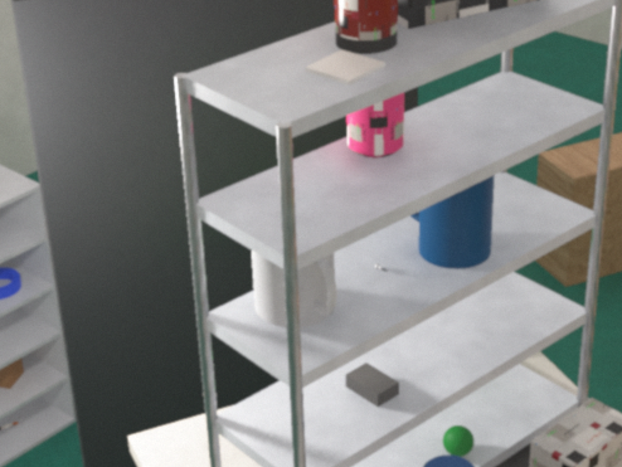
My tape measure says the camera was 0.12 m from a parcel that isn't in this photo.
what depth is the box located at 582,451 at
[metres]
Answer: 1.57 m
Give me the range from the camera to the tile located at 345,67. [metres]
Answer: 1.26 m
